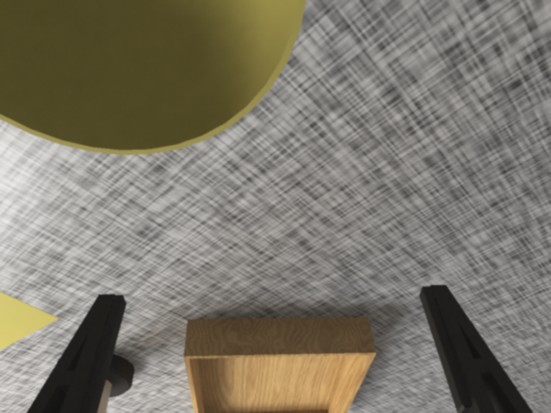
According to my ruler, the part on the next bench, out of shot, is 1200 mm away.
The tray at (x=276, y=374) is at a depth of 558 mm.
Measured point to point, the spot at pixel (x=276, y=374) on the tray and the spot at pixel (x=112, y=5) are 472 mm apart.
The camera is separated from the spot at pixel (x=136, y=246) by 370 mm.
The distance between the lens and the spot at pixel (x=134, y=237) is 362 mm.
